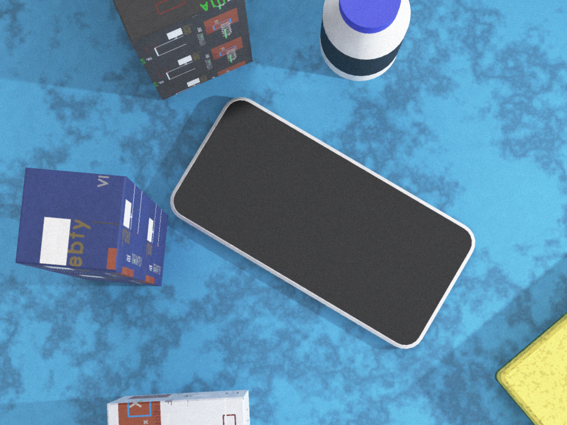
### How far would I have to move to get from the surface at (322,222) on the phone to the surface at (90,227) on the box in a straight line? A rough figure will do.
21 centimeters

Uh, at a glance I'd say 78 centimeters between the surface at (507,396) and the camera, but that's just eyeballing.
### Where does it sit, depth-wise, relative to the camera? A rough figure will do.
73 centimeters

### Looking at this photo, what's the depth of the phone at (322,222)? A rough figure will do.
73 centimeters

